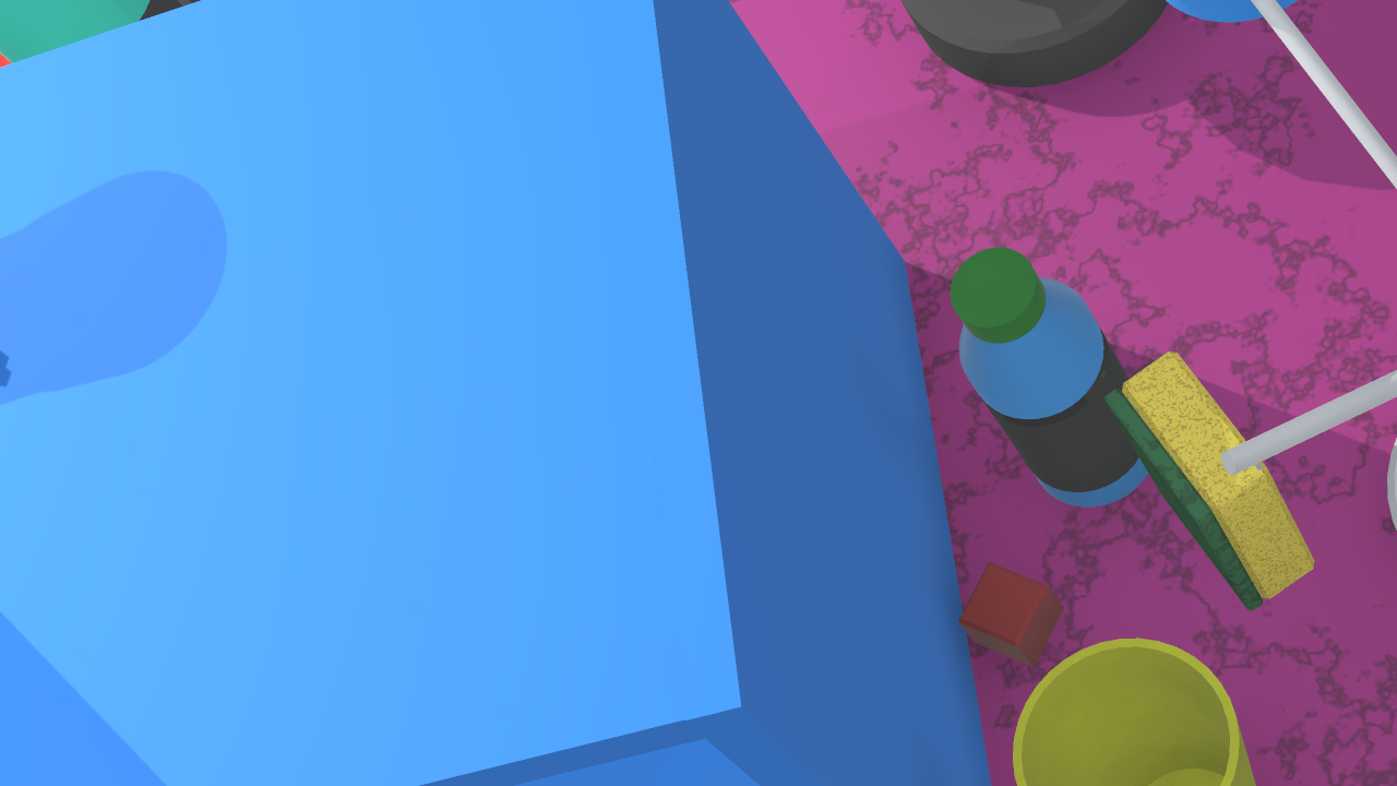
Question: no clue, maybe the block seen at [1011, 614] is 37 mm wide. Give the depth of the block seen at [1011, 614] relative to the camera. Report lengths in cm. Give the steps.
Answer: Real size: about 3.2 cm
Edge pixels: (972, 594), (1050, 633)
Apparent size = sqrt((1050 - 972)^2 + (633 - 594)^2) = 87 px
Focal length: about 2990 px
Depth = focal length * real size / apparent size = 2990 * 3.2 / 87 = 110.0 cm
